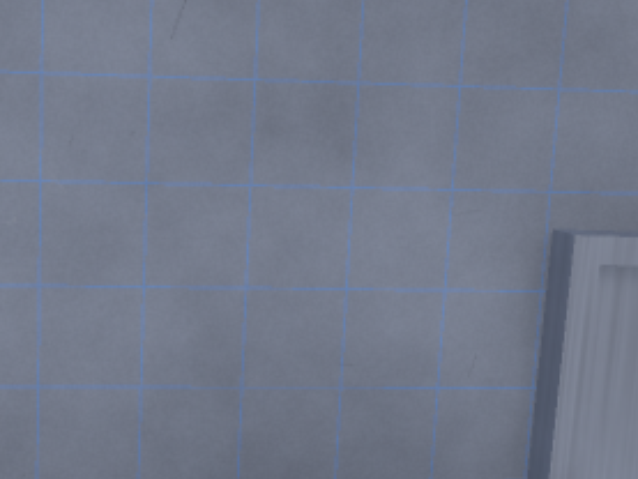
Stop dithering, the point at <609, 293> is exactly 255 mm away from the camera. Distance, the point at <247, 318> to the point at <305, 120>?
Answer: approx. 47 mm
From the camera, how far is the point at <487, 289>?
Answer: approx. 251 mm
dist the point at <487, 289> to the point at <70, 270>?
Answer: approx. 97 mm
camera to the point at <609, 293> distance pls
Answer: 255 mm
